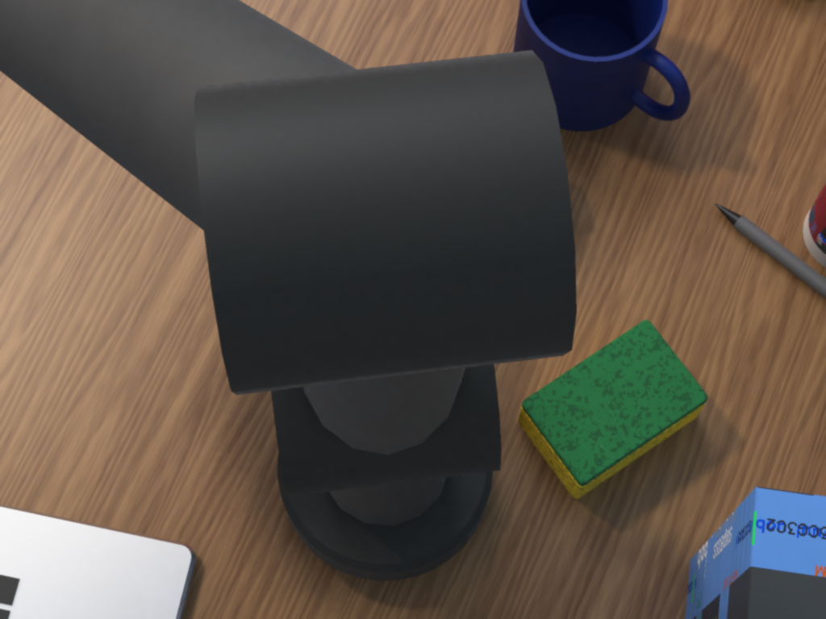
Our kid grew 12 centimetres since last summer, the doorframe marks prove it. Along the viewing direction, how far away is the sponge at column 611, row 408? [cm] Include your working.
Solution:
True span: about 6.5 cm
Opposite edges: (580, 362), (643, 453)
Apparent span = sqrt((643 - 580)^2 + (453 - 362)^2) = 111 px
Focal length: about 1590 px
Distance from the camera = focal length * true span / apparent span = 1590 * 6.5 / 111 = 93.1 cm
